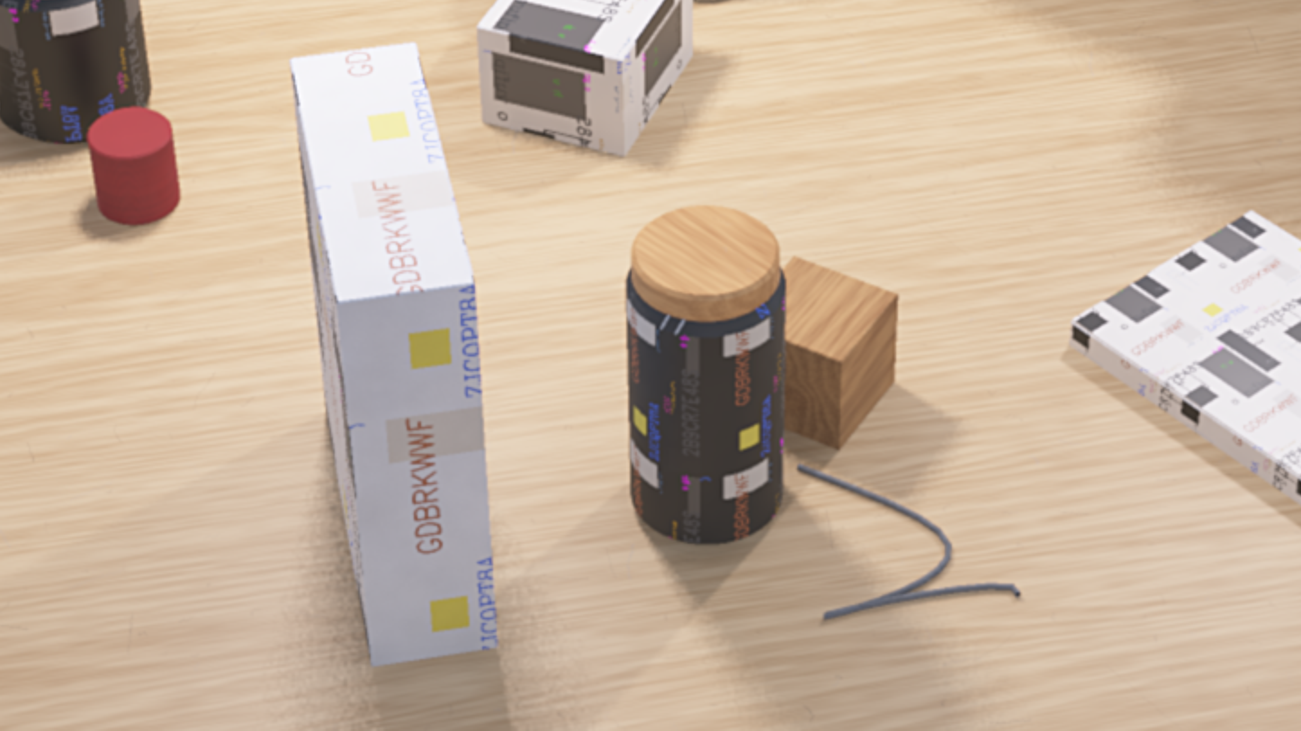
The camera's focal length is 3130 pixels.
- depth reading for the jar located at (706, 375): 135 cm
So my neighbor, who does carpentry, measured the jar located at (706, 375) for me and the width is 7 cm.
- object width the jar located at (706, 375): 7 cm
